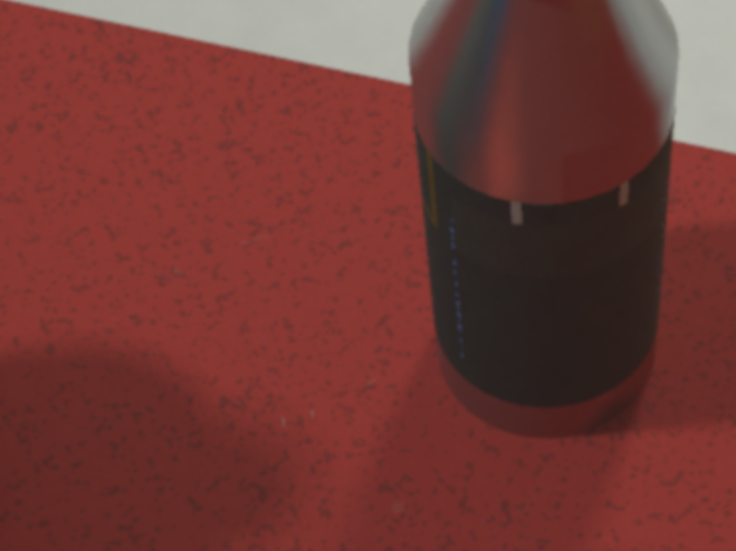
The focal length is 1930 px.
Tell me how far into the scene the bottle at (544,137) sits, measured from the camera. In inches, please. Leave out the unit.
14.7
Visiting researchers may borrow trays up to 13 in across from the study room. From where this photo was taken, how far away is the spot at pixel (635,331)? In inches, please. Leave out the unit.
17.4
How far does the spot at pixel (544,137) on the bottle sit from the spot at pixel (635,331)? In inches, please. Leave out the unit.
3.3
